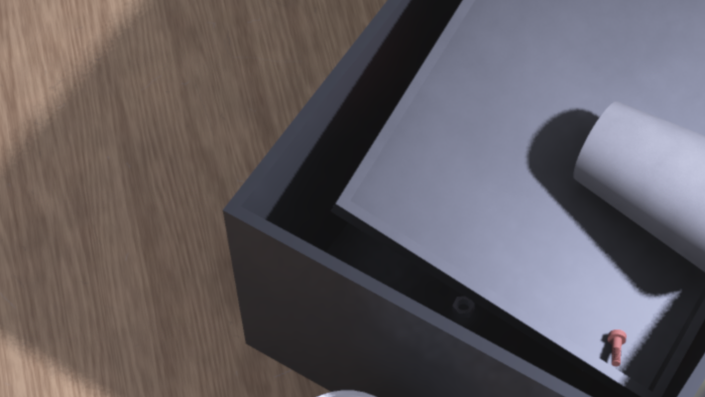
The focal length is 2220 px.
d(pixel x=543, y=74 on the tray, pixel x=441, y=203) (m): 0.11
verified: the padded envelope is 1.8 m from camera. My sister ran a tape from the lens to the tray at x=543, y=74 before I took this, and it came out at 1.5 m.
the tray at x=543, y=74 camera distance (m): 1.5
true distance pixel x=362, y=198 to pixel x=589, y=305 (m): 0.17
